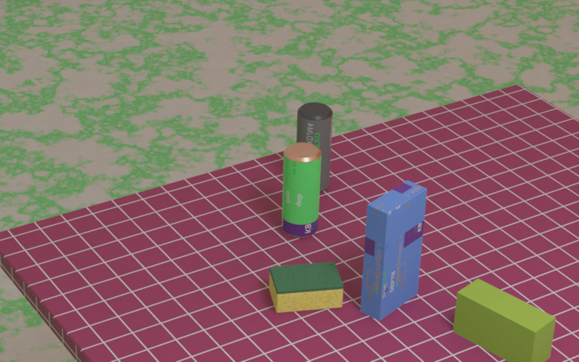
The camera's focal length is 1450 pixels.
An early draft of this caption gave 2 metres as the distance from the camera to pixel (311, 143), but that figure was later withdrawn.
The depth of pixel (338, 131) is 3.7 metres.
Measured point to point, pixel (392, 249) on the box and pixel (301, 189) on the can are 0.2 metres apart.
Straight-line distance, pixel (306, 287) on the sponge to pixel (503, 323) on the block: 0.3 metres.
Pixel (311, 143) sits 2.2 metres from the camera.
